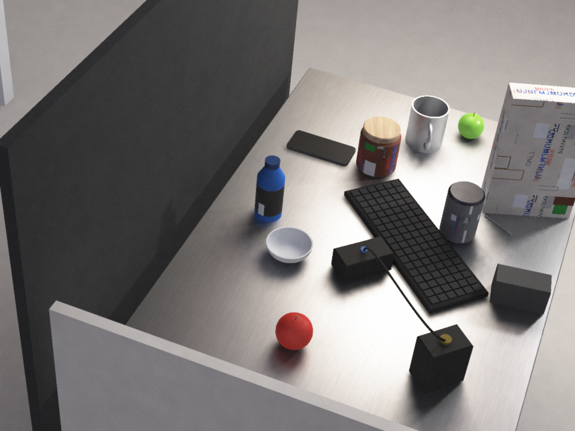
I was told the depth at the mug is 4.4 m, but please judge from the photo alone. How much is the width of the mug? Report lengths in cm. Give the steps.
Distance from the camera ≈ 226.6 cm
Edge pixels: (409, 120), (445, 128)
Apparent size = √((445 - 409)² + (128 - 120)²) = 37 px
Focal length ≈ 1030 px
True size = distance from the camera × apparent size / focal length = 226.6 × 37 / 1030 = 8.1 cm
